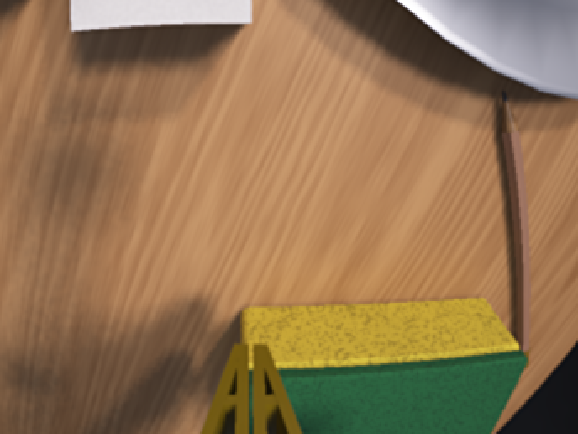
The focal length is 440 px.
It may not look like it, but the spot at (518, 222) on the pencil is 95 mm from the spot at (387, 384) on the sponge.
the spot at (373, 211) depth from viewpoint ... 185 mm
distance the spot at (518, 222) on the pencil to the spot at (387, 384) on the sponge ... 95 mm
